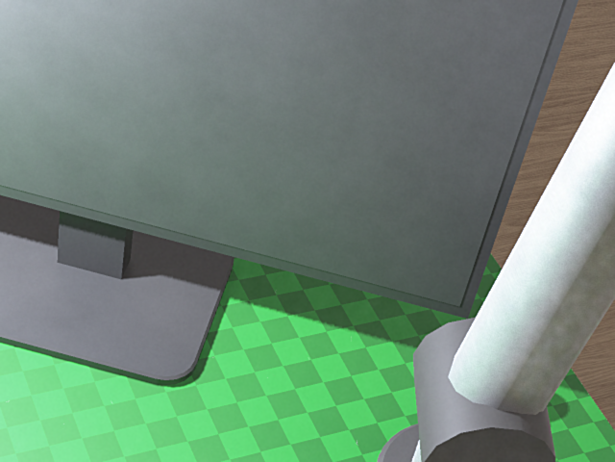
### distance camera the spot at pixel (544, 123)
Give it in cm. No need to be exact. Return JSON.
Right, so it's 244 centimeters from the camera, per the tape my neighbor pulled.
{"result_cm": 244}

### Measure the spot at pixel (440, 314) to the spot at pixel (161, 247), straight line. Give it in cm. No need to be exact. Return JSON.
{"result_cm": 24}

